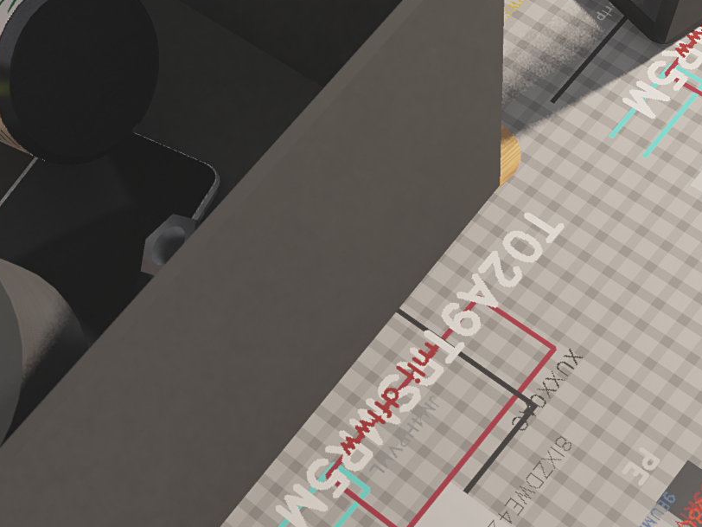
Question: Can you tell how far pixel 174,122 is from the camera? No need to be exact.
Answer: Around 61 cm.

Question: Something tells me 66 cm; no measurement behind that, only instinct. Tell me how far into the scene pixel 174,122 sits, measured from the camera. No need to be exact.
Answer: The camera is 61 cm from pixel 174,122.

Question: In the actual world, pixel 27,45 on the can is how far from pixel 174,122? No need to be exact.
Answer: roughly 11 cm

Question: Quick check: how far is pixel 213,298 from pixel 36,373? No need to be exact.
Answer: Close to 7 cm.

